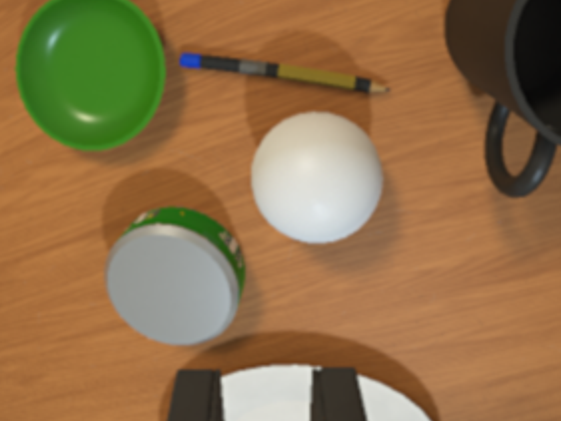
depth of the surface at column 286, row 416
373 millimetres.
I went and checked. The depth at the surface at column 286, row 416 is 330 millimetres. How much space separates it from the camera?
330 millimetres.
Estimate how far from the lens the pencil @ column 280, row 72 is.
241 millimetres.
